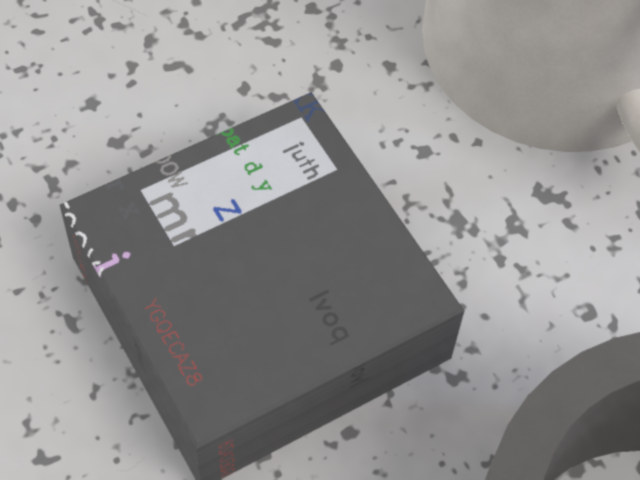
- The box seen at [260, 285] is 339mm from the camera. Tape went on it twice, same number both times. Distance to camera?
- 339mm.
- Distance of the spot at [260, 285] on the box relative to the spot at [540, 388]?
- Approximately 75mm.
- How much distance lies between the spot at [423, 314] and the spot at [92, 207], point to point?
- Approximately 89mm.
